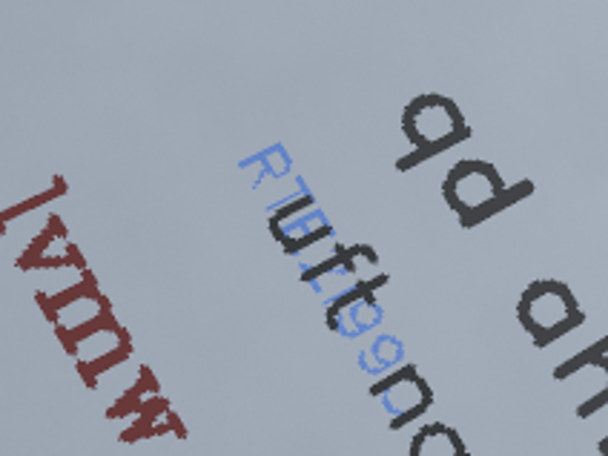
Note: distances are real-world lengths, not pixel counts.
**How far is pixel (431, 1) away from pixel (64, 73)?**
about 85 mm

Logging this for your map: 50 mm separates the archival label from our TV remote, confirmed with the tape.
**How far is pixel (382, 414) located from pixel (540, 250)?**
about 54 mm

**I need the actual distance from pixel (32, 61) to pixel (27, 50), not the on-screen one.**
about 3 mm

